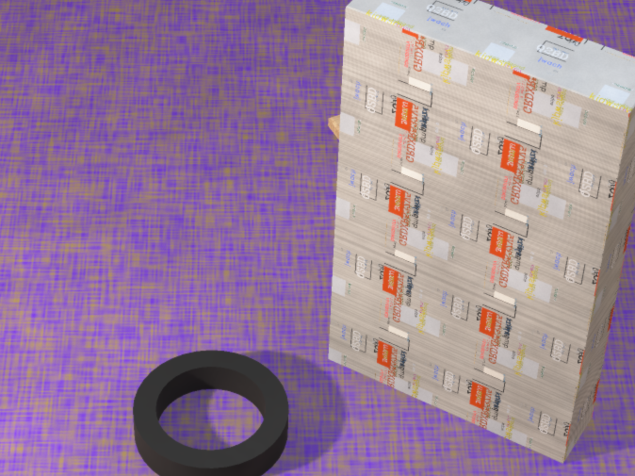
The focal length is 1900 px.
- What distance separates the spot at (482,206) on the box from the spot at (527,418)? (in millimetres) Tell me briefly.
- Approximately 182 millimeters.
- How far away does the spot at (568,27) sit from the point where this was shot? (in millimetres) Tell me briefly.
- About 1668 millimeters from the camera.
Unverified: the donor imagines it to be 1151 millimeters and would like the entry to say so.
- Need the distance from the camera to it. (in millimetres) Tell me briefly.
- It's roughly 1668 millimeters from the lens.
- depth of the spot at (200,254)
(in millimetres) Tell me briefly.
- Roughly 1452 millimeters from the viewpoint.
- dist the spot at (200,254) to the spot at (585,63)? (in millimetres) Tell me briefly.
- I'd say 428 millimeters.
